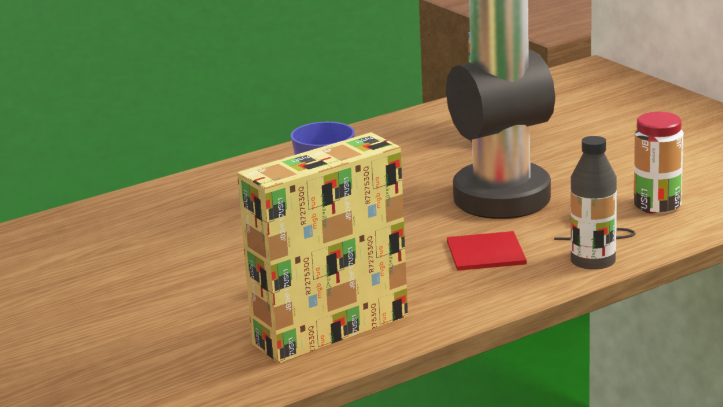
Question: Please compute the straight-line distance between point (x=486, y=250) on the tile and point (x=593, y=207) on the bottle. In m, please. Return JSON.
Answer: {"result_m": 0.16}

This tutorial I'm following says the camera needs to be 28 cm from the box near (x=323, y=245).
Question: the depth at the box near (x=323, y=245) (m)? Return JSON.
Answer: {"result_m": 1.92}

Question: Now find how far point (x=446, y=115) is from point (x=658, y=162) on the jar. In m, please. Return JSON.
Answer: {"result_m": 0.49}

